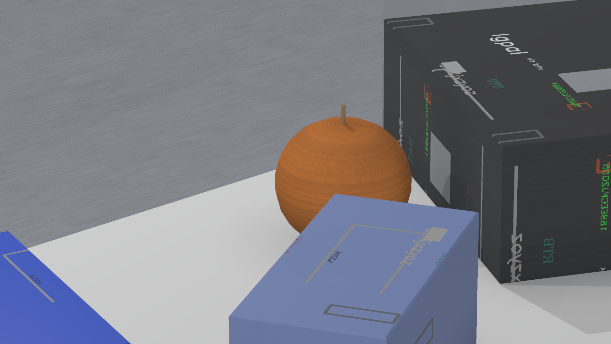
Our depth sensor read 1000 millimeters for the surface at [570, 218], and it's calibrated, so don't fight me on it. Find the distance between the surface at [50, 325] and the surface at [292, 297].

77 millimeters

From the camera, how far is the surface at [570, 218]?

1000 millimeters

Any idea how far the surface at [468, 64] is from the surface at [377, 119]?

1800 millimeters

